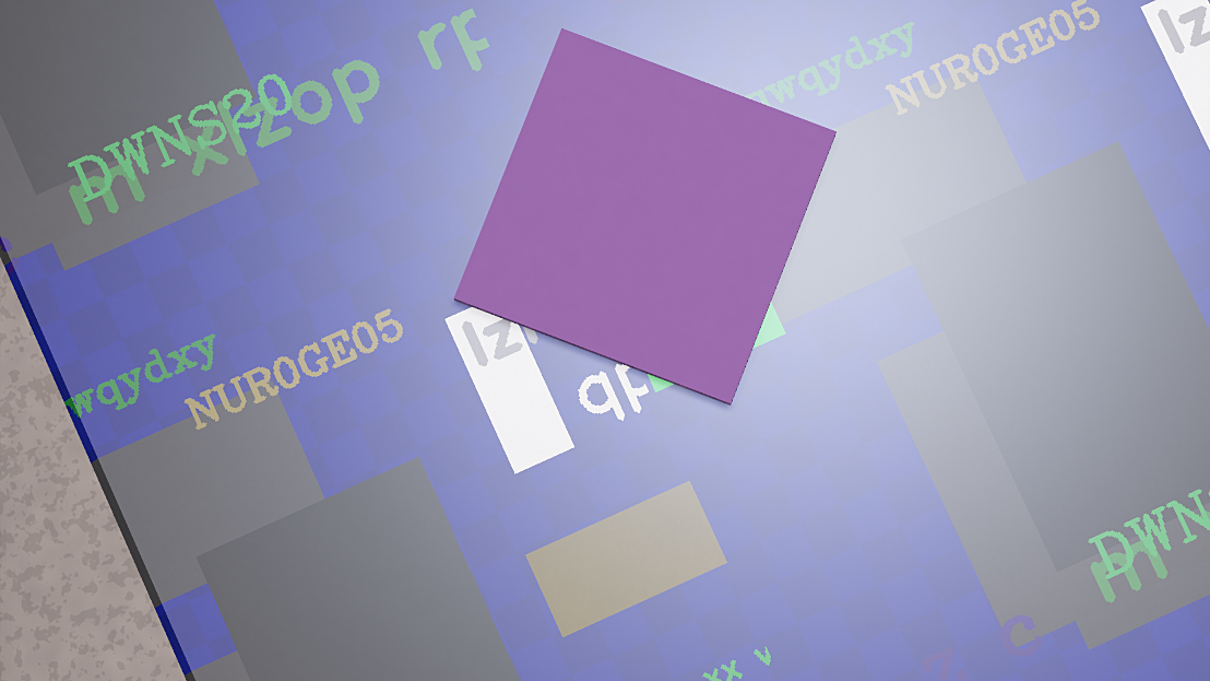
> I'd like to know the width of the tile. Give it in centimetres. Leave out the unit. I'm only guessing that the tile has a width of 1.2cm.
6.4
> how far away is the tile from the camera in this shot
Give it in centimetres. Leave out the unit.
92.3
